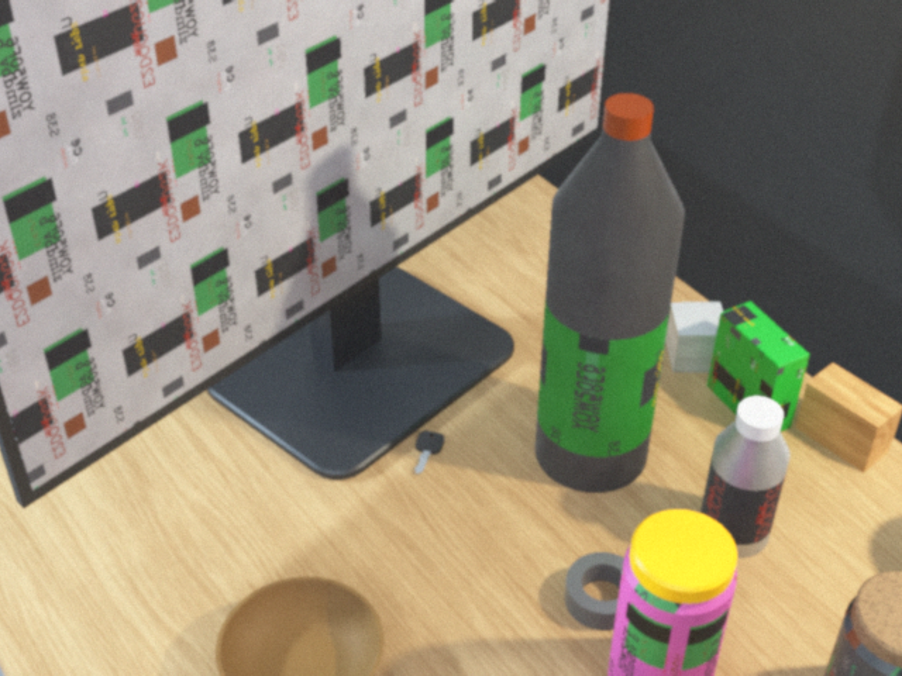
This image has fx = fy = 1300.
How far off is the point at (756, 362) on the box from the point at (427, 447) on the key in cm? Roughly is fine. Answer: Measured in 3D, the distance from the point at (427, 447) on the key to the point at (756, 362) on the box is 26 cm.
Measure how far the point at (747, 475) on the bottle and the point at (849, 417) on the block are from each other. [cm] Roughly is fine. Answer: As the crow flies, the point at (747, 475) on the bottle to the point at (849, 417) on the block is 15 cm.
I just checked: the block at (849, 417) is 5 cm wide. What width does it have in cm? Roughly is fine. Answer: Edge to edge, the block at (849, 417) spans 5 cm.
